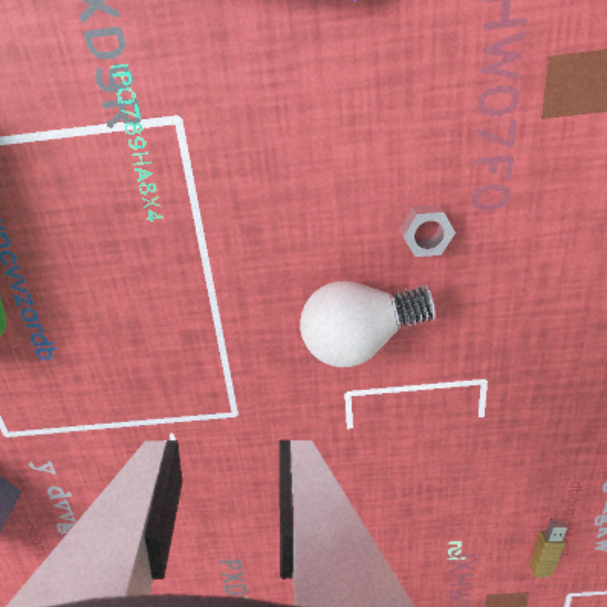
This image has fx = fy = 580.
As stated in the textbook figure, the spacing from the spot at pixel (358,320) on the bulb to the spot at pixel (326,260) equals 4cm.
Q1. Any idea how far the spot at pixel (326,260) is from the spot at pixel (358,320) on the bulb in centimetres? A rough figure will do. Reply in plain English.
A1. From what you told me, 4cm.

